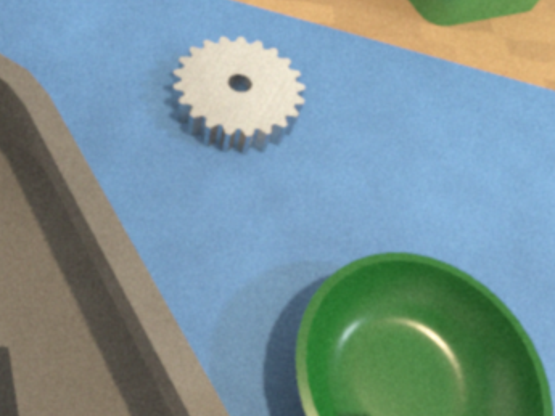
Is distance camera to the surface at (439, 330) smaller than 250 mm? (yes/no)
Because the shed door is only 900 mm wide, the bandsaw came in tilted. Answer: Yes.
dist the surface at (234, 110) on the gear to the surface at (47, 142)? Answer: ~79 mm.
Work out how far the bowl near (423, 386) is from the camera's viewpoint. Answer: ~165 mm.
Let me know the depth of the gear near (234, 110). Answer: ~196 mm.
